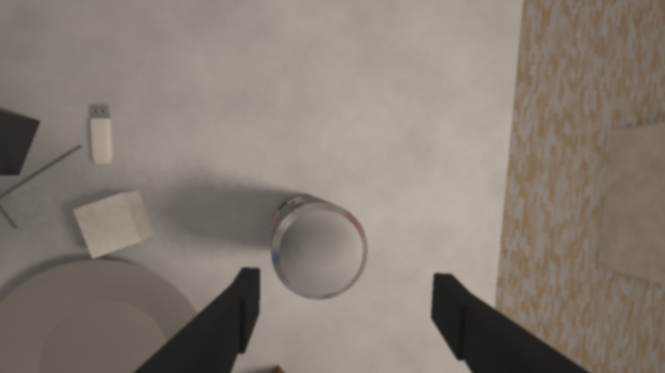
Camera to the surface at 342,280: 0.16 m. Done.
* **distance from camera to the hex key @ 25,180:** 0.234 m
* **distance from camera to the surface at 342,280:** 0.16 m
